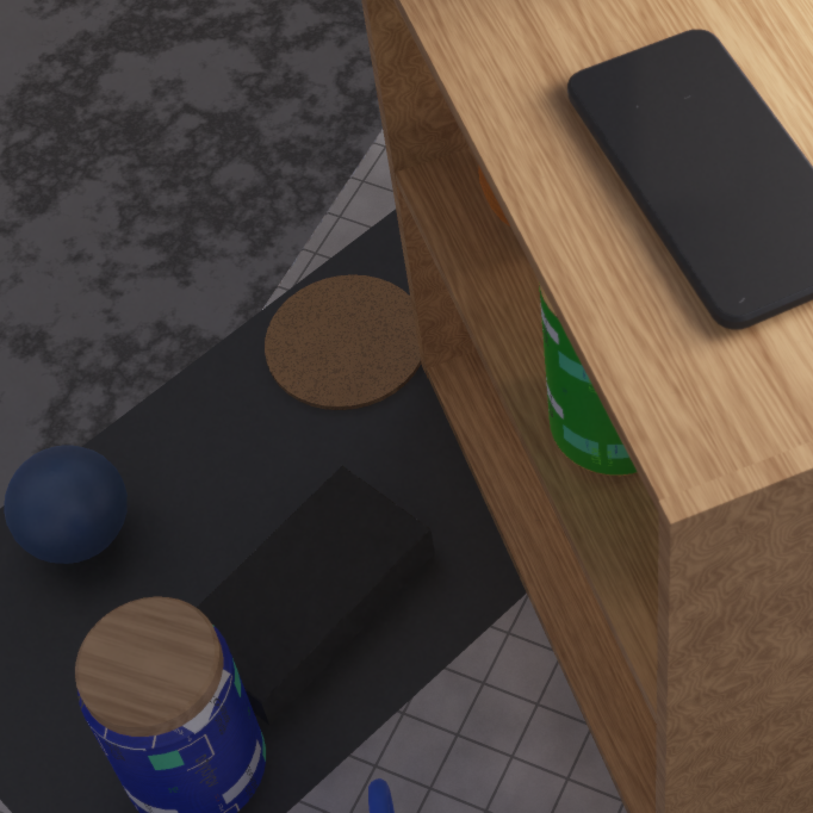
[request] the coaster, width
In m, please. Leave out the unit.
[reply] 0.092
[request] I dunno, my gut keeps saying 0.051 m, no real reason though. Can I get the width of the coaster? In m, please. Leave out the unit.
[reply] 0.092
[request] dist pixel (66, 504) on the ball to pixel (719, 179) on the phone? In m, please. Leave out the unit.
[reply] 0.482
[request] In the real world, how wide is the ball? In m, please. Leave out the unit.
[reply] 0.065
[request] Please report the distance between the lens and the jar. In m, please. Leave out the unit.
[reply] 0.909
